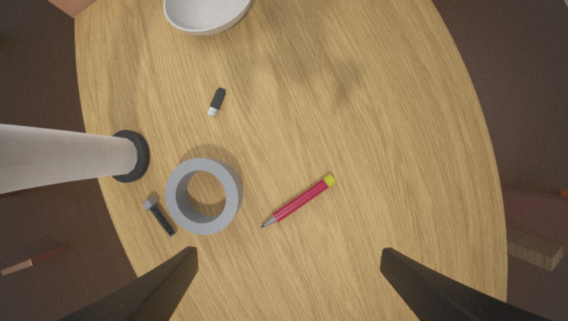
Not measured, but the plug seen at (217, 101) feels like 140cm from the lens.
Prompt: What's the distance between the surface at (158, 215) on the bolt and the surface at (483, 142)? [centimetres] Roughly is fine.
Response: A string stretched from the surface at (158, 215) on the bolt to the surface at (483, 142) would measure 62cm.

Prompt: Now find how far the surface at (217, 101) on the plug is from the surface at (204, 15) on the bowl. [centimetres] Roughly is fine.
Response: Going straight from the surface at (204, 15) on the bowl to the surface at (217, 101) on the plug covers 17cm.

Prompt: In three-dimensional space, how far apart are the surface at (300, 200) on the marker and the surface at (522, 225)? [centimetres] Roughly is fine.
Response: The segment joining the surface at (300, 200) on the marker and the surface at (522, 225) has a length of 163cm.

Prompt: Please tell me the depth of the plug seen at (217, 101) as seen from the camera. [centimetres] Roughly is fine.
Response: The scene depth at the plug seen at (217, 101) is 37cm.

